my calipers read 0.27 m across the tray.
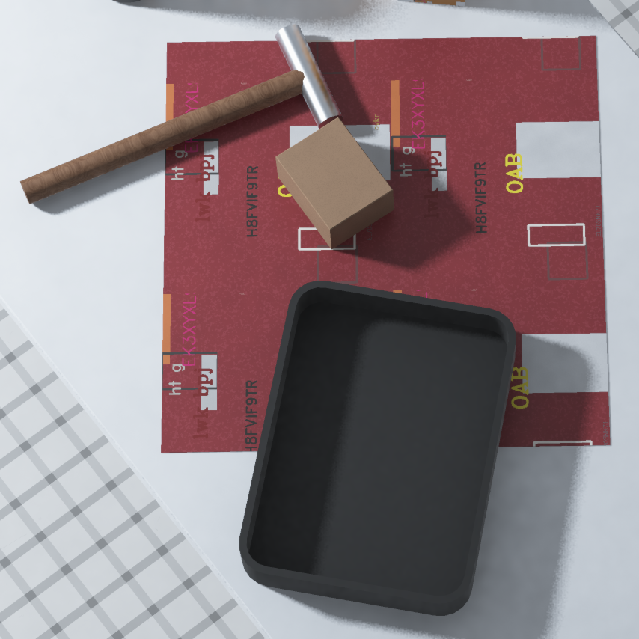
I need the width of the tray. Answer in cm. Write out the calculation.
Actual size ~ 27.0 cm (from the question)
There's nothing to calculate: the width is 27.0 cm.
